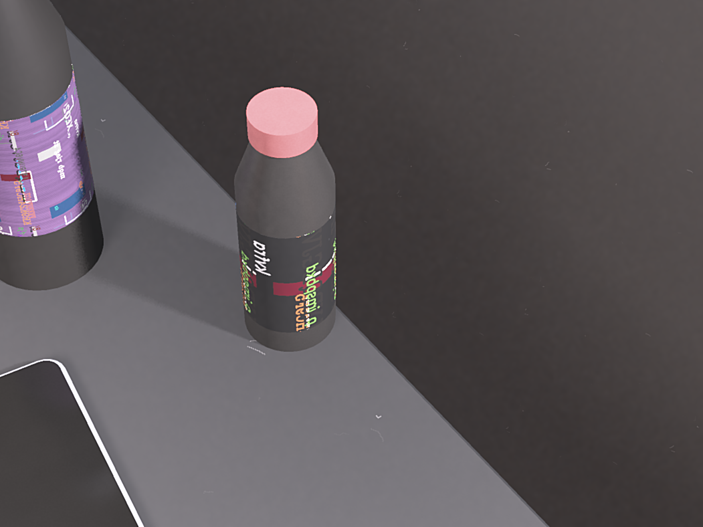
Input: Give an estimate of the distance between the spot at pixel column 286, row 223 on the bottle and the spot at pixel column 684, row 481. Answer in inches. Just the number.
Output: 21.1
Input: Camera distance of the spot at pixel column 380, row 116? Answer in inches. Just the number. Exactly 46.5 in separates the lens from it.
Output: 46.5
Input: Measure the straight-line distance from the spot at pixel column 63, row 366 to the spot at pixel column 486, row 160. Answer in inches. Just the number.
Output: 18.5
